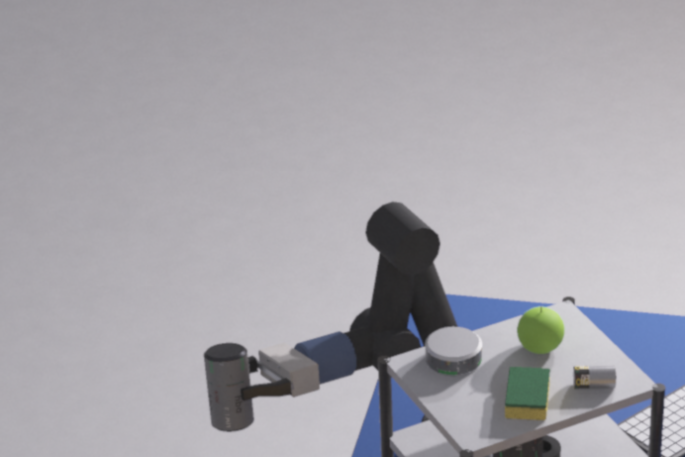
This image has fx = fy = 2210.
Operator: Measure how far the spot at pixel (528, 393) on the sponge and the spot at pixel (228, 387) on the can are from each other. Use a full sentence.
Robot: The spot at pixel (528, 393) on the sponge and the spot at pixel (228, 387) on the can are 45 cm apart.
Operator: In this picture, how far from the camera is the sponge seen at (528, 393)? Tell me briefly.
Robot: The sponge seen at (528, 393) sits 321 cm from the camera.
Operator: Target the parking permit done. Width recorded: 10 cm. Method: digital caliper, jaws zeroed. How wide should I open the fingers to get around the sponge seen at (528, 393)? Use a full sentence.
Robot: The true width of the sponge seen at (528, 393) is 6 cm.
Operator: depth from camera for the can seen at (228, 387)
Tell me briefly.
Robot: The depth of the can seen at (228, 387) is 331 cm.
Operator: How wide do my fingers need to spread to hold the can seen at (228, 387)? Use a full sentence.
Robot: The width across the can seen at (228, 387) works out to 6 cm.
